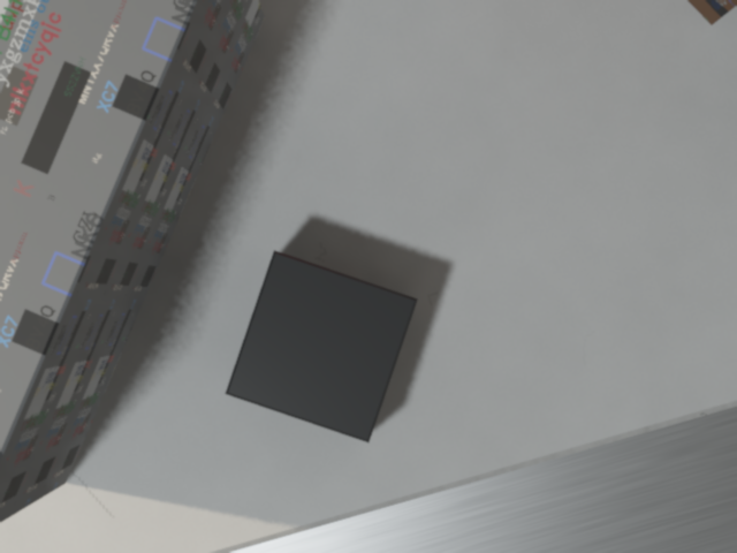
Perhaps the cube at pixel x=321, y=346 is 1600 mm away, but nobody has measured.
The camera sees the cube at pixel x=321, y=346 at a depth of 723 mm.
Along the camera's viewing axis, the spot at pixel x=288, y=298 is 723 mm out.
